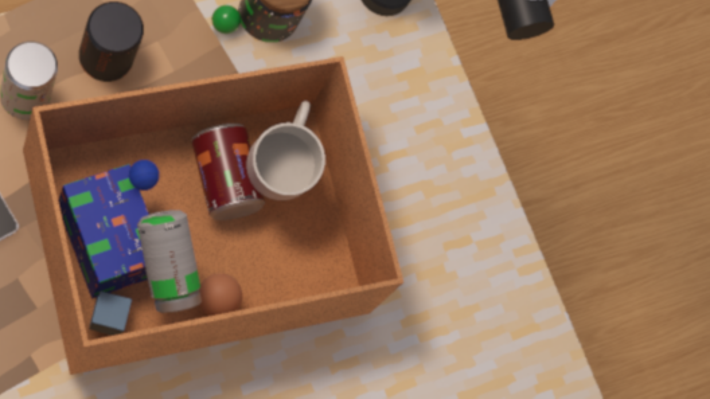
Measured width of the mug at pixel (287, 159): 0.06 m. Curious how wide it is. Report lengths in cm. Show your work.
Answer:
Physical span = 6.0 cm (from the question)
So the width is 6.0 cm.
